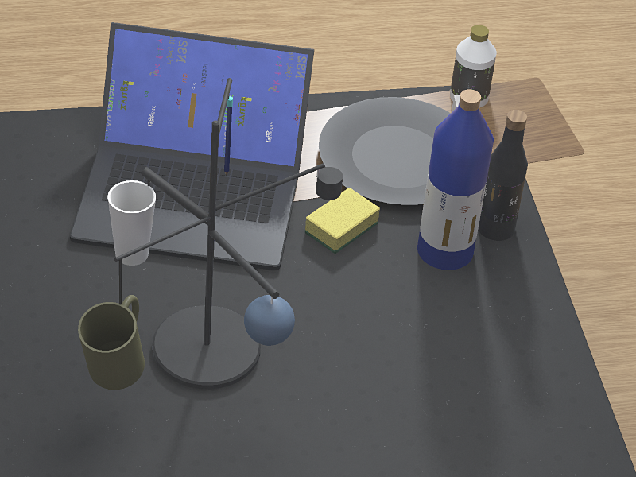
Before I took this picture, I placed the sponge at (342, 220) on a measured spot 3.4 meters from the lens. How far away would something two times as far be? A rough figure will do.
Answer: 6.8 meters
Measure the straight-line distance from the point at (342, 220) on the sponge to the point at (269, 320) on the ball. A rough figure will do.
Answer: 0.6 meters
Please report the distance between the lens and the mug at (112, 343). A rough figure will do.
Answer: 3 meters
